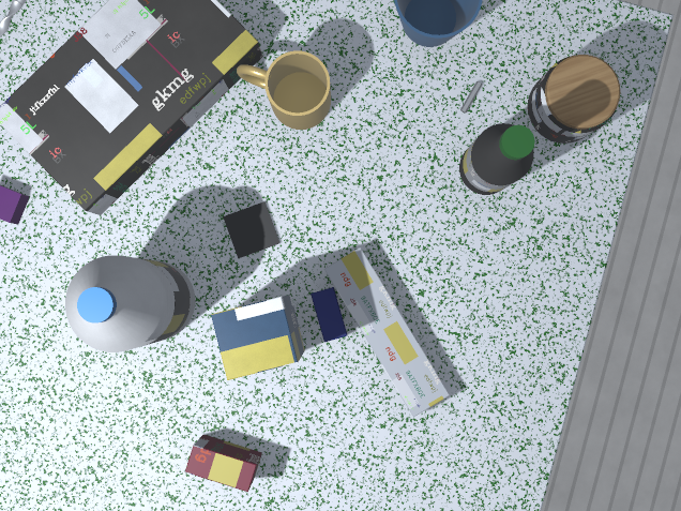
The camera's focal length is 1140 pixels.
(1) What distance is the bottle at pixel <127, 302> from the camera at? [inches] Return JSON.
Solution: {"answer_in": 38.9}
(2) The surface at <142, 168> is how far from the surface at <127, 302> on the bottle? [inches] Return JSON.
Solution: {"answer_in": 11.5}
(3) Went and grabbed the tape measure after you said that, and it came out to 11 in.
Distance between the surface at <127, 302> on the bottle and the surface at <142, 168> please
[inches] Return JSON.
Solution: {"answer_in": 11}
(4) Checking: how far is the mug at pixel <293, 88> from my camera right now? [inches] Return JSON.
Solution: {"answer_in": 47.7}
